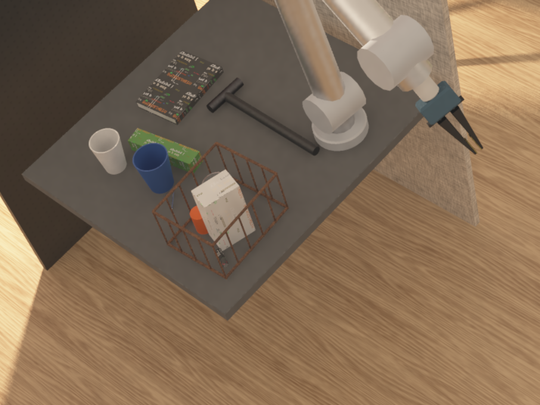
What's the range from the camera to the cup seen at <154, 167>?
3.35 metres or so.
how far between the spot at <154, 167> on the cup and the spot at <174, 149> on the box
Roughly 0.07 metres.
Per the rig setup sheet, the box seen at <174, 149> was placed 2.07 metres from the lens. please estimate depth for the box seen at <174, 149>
It's 2.07 metres.
